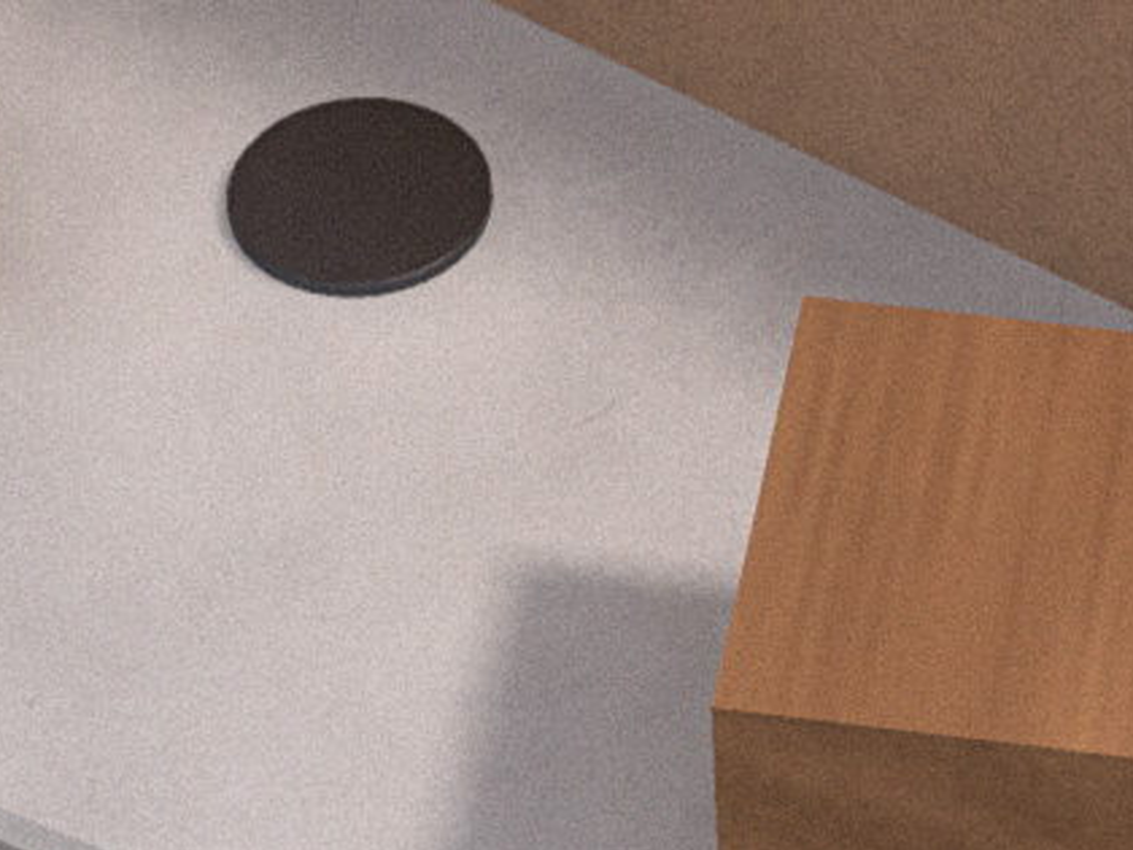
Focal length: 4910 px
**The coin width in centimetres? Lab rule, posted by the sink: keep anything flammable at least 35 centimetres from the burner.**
Edge to edge, the coin spans 2.6 centimetres.

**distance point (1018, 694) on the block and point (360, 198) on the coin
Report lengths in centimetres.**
The Euclidean distance from point (1018, 694) on the block to point (360, 198) on the coin measures 12.3 centimetres.

